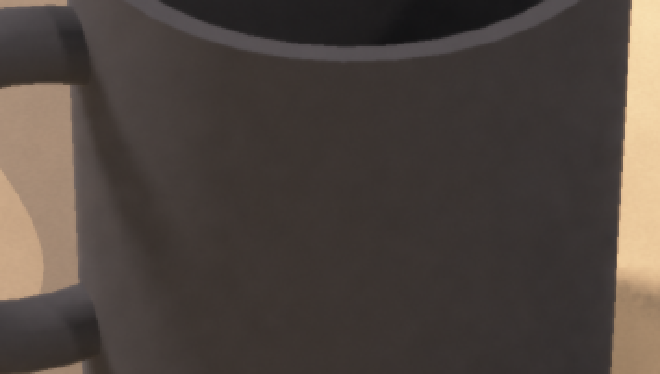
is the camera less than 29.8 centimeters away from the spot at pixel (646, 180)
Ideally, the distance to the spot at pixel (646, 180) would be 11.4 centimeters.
no

